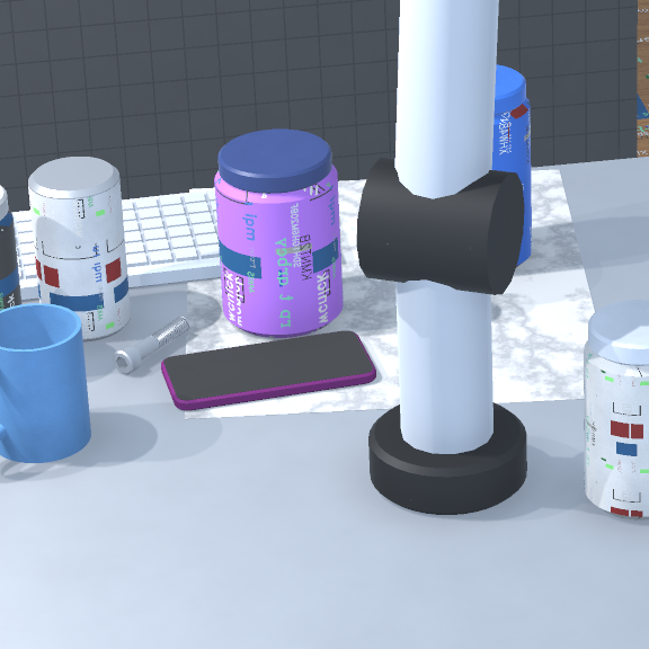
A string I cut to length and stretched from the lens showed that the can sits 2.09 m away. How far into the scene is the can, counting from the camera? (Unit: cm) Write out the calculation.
Distance ~ 209.0 cm (given)
There's nothing to calculate: the depth is 209.0 cm.
